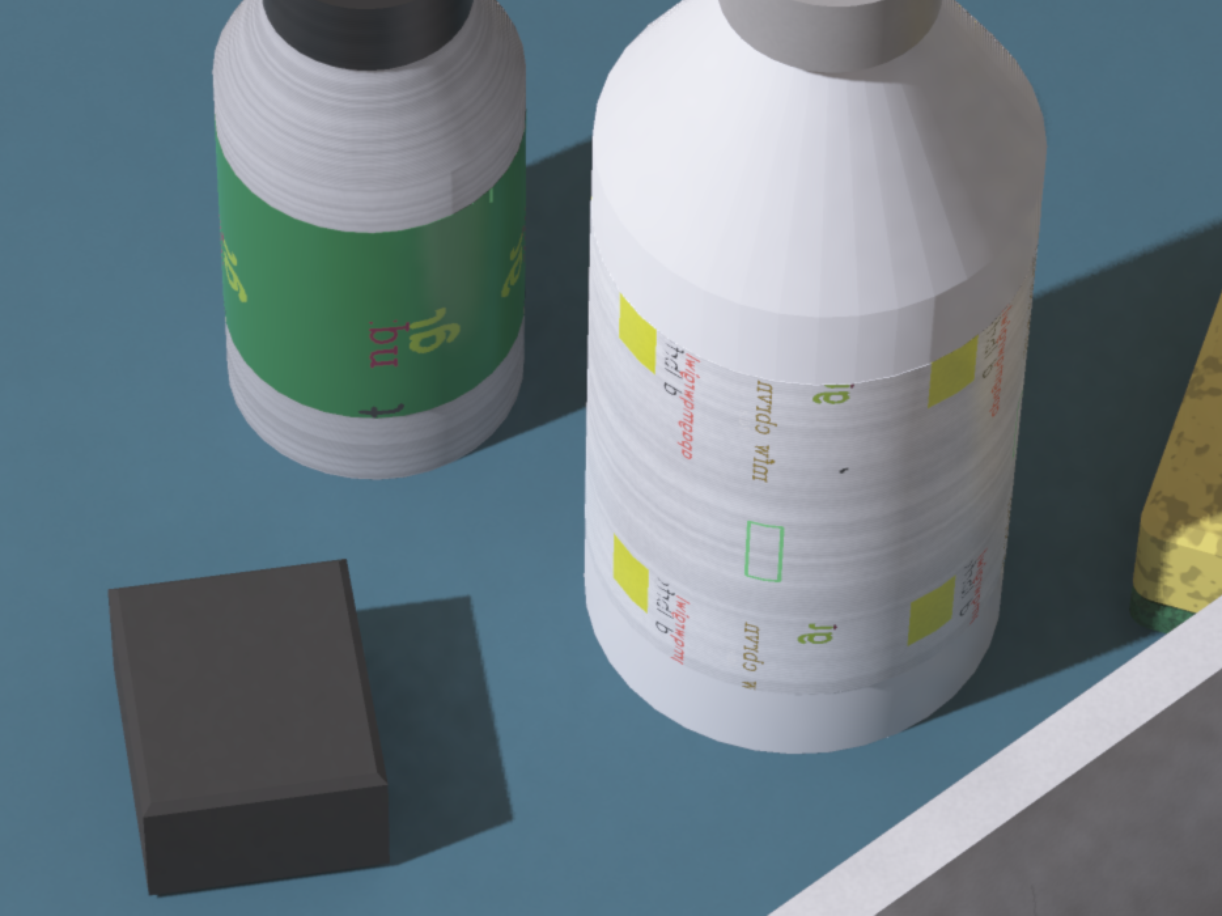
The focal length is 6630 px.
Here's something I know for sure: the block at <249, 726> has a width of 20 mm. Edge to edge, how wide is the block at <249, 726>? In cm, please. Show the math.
Actual span = 2.0 cm (as stated)
So the width is 2.0 cm.
